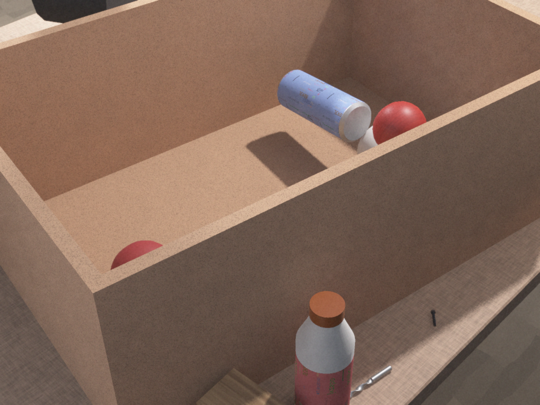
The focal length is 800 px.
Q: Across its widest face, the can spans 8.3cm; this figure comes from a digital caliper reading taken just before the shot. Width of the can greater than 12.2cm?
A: No
